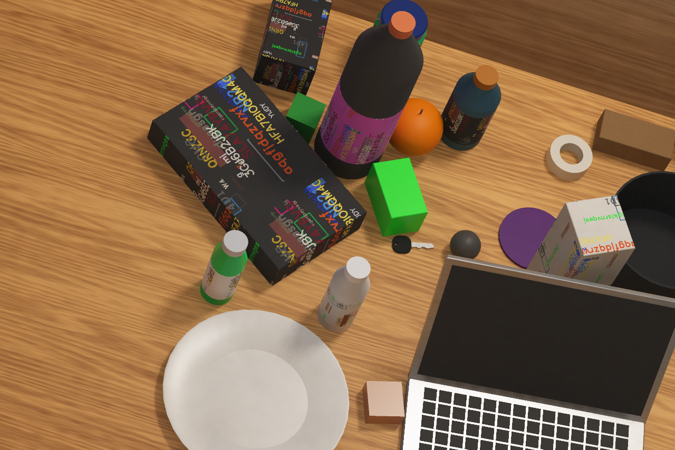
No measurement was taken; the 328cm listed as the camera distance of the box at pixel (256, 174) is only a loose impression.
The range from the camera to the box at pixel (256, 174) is 355cm.
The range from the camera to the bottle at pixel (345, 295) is 344cm.
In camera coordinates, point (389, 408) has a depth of 346cm.
